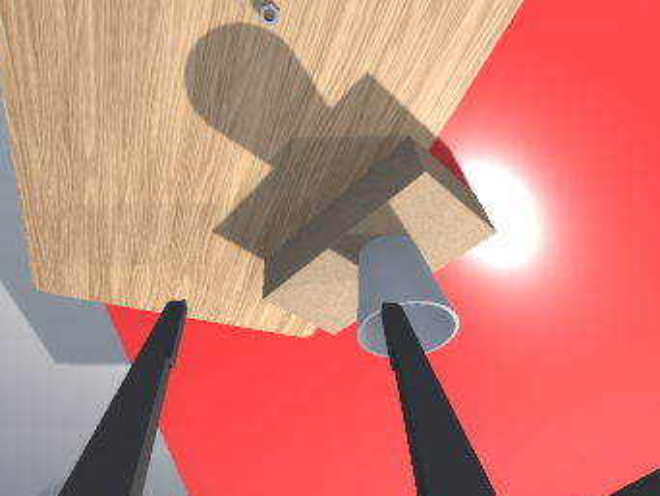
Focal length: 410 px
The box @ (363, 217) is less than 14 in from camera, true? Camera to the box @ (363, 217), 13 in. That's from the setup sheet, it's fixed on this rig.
yes
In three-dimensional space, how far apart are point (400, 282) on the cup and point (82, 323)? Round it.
It comes to 61 in.
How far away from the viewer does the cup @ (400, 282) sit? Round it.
That's 12 in.
